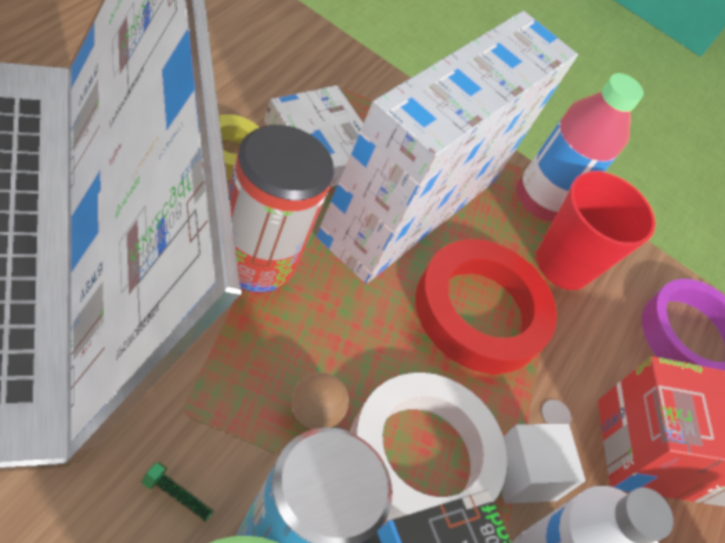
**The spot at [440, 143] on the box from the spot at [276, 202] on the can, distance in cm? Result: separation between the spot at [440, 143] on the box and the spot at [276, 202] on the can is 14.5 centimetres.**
14.5 cm

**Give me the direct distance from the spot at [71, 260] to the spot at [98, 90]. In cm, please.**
15.7 cm

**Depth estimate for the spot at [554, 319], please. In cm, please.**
83.5 cm

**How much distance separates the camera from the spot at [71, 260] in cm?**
72 cm

